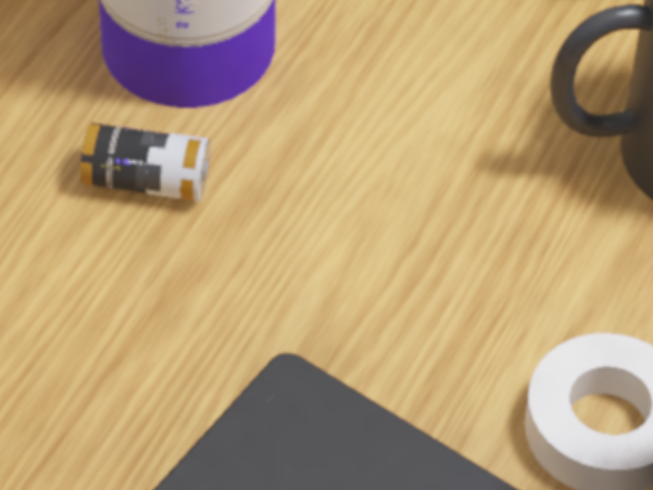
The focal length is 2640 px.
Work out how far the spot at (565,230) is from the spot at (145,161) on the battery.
17.5 centimeters.
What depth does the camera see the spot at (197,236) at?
108.1 centimeters.
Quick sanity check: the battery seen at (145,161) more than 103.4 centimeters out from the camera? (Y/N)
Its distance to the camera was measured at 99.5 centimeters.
N.
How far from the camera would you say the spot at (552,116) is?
104.1 centimeters.
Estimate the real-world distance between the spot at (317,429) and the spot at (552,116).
18.2 centimeters.
